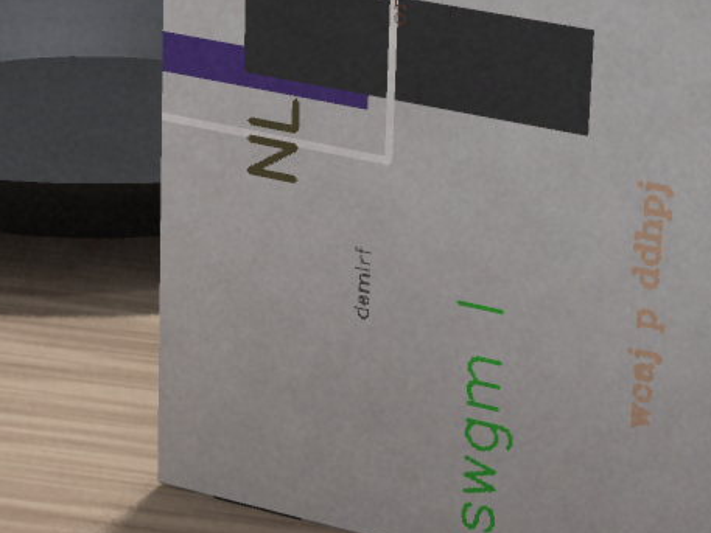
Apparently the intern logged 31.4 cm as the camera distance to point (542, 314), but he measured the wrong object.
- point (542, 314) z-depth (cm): 39.5
